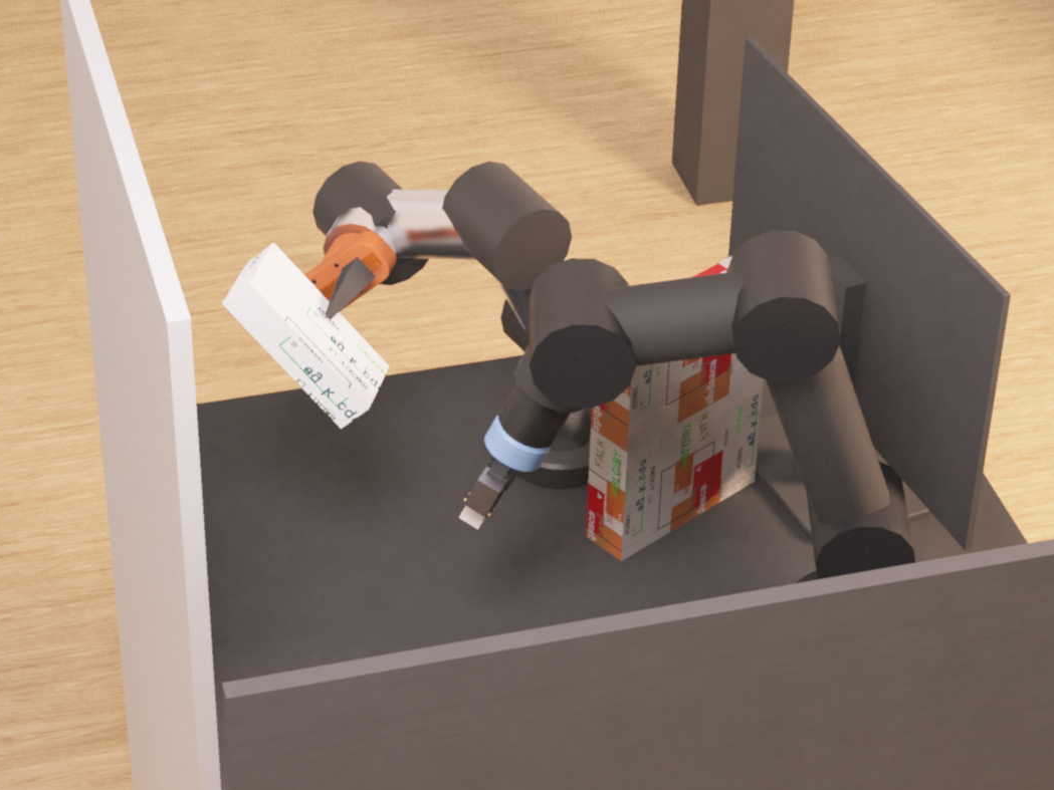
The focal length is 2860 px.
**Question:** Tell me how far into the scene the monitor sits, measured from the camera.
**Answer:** Approximately 2.99 m.

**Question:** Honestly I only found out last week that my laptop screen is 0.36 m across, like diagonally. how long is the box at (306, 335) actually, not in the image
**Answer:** I'd say 0.18 m.

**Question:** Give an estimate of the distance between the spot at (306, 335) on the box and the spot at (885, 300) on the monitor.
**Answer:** 0.61 m

